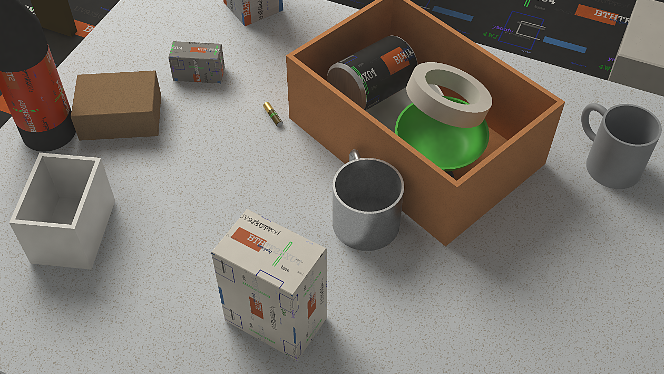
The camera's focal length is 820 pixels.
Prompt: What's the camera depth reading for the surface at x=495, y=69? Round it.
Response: 1.08 metres

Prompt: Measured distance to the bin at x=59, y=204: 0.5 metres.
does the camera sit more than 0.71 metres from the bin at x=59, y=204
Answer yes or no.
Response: no

